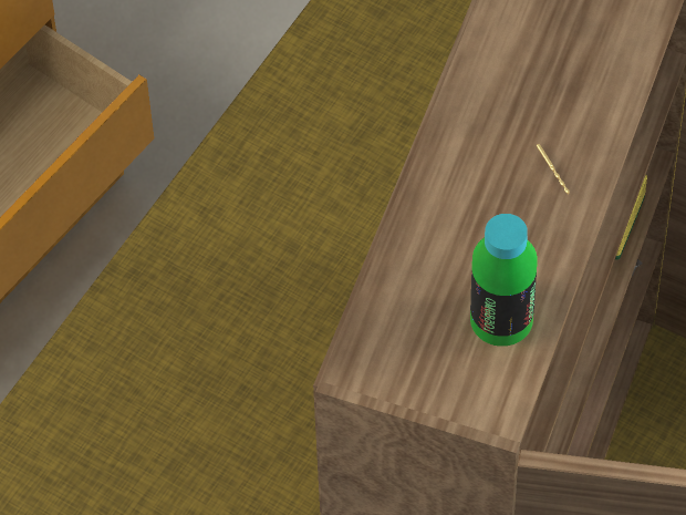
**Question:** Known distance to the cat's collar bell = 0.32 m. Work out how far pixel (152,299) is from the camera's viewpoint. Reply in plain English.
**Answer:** 3.02 m, roughly.

